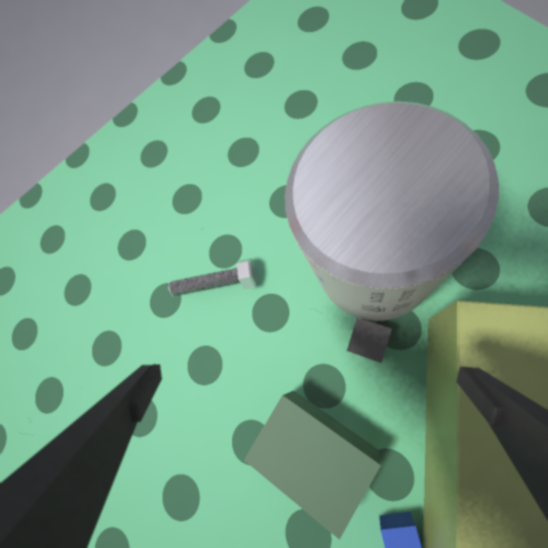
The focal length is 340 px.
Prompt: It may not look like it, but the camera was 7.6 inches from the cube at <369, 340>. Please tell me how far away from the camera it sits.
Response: 7.6 inches

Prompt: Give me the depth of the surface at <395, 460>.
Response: about 7.6 inches

